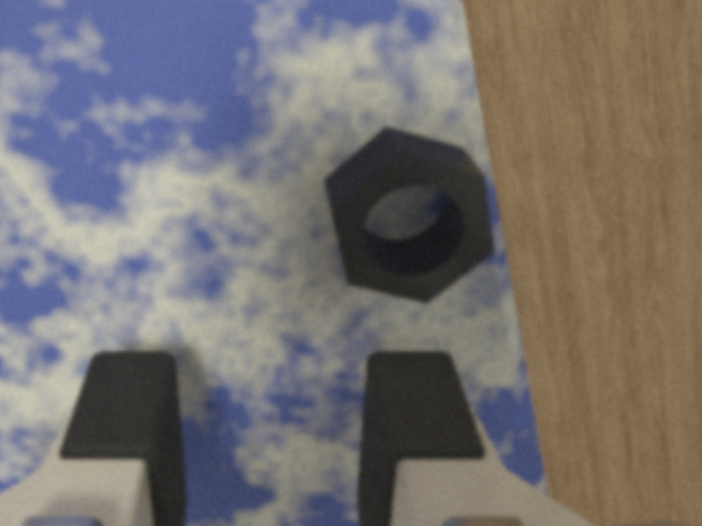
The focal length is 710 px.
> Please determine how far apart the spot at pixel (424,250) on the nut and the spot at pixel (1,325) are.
53 millimeters
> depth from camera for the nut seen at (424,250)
82 millimeters
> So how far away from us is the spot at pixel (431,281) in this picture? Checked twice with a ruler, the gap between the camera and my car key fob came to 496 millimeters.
79 millimeters
